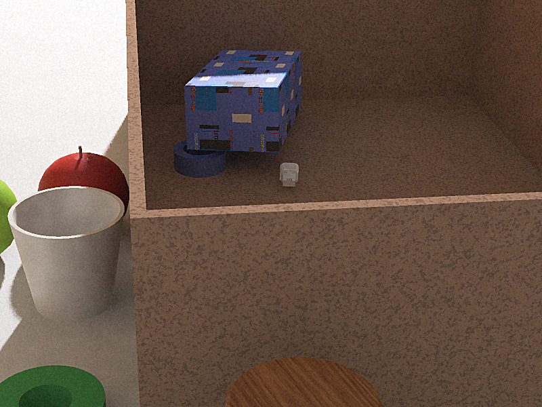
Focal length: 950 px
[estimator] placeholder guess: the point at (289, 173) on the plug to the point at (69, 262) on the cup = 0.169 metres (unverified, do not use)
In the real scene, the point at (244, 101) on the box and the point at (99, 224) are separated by 0.221 metres, point to point.
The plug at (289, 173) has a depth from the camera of 0.883 metres.
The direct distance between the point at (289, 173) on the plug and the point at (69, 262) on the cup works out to 0.285 metres.
